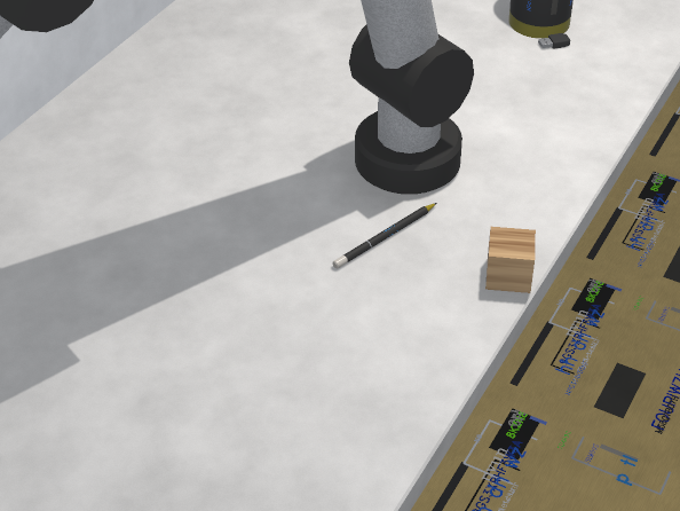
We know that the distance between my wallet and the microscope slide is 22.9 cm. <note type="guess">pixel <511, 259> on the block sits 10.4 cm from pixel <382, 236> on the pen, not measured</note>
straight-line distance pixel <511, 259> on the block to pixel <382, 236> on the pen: 12.6 cm
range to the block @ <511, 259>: 105.8 cm
